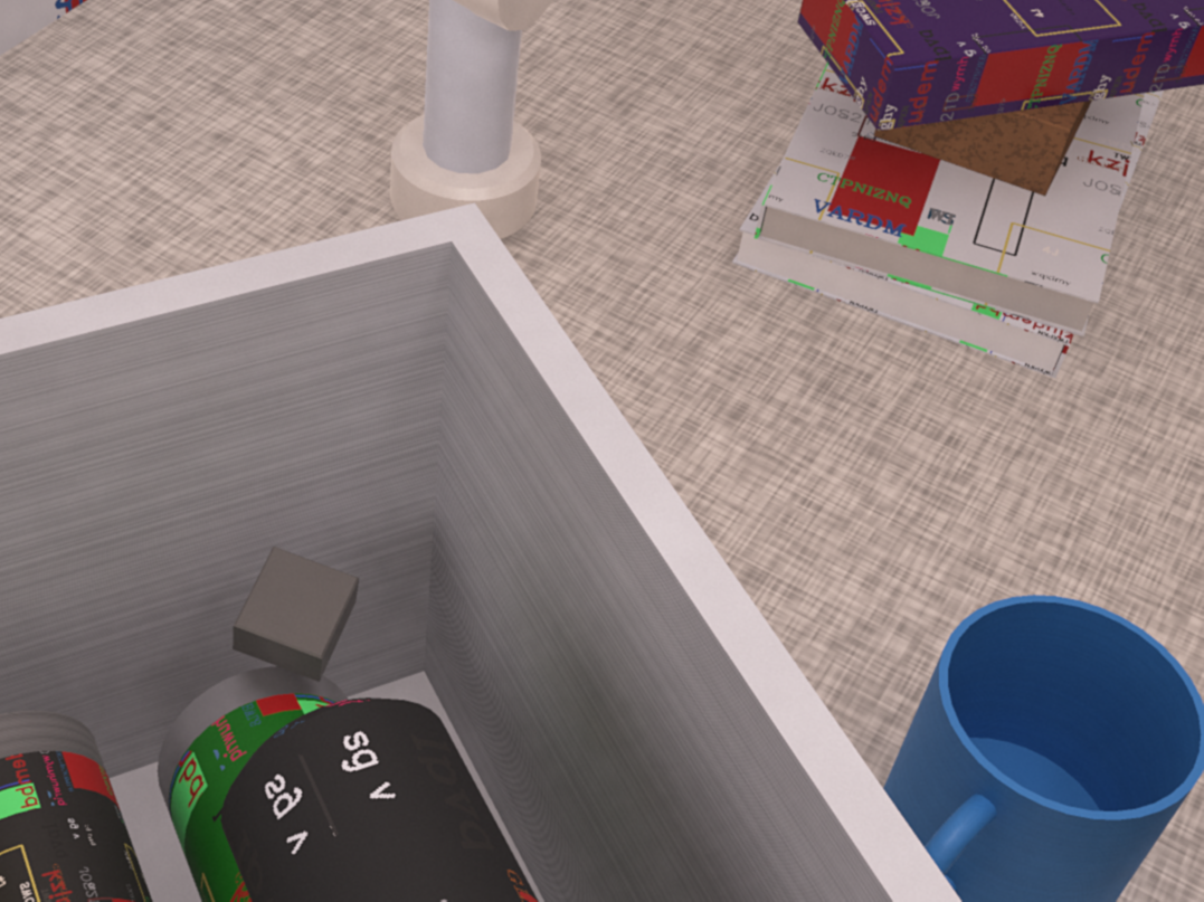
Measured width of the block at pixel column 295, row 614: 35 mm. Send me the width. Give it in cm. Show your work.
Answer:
Actual span ~ 3.5 cm (given)
There's nothing to calculate: the width is 3.5 cm.
